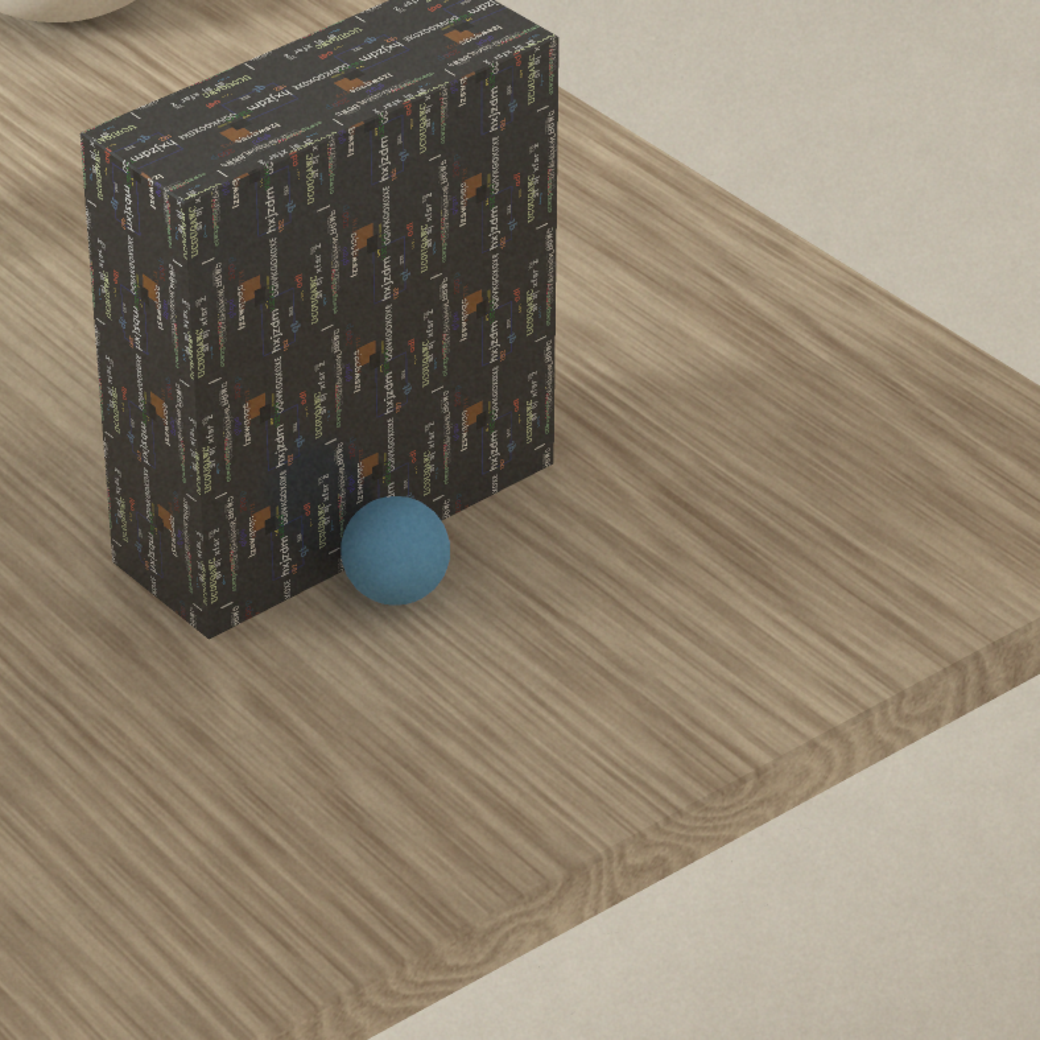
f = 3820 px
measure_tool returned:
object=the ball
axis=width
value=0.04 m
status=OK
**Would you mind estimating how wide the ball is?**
0.04 m

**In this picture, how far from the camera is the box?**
around 1.37 m

